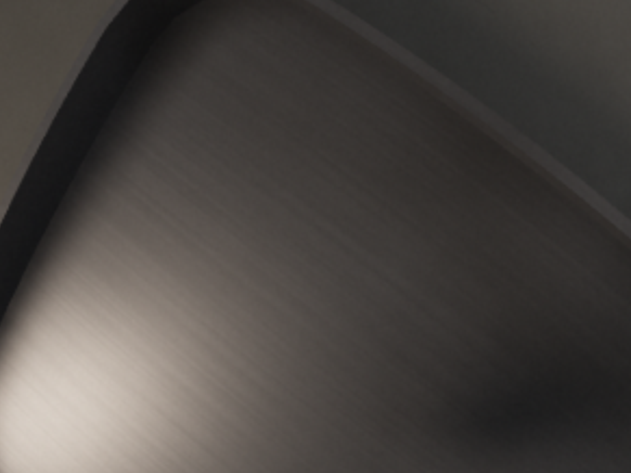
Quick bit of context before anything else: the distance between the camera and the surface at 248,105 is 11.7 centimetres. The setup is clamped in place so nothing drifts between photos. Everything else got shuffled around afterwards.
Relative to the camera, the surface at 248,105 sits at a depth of 11.7 centimetres.
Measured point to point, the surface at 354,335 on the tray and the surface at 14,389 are 8.3 centimetres apart.
